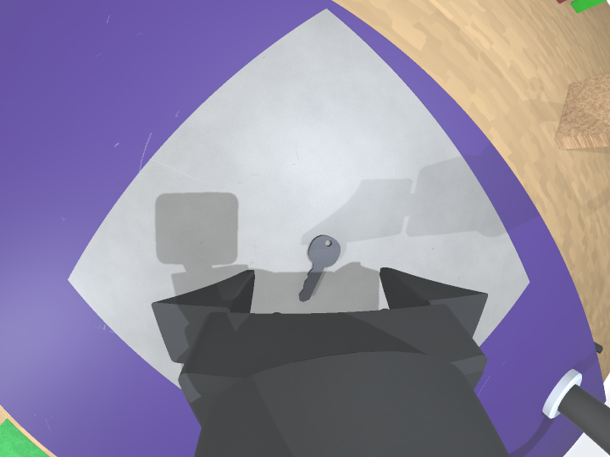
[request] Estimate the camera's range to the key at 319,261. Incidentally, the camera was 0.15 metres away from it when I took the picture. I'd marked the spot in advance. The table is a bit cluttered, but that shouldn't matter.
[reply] 0.15 metres.
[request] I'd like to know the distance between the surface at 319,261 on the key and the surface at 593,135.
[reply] ~1.287 metres.
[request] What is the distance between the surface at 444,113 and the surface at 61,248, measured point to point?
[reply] ~0.275 metres.
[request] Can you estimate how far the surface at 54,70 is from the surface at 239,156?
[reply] ~0.17 metres.
